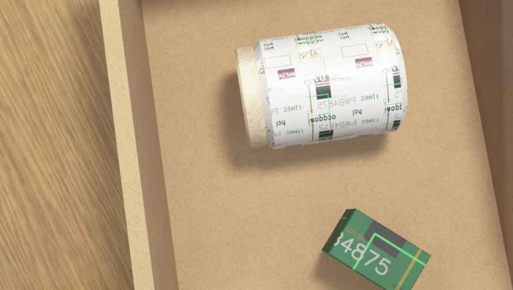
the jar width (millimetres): 83
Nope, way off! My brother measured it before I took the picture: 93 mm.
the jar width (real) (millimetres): 93
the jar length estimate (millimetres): 135
